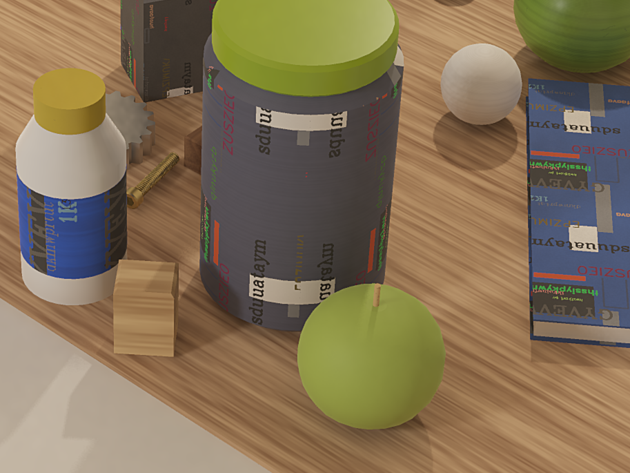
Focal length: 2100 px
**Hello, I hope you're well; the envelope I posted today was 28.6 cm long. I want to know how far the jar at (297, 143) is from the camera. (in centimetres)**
84.1 cm or so.

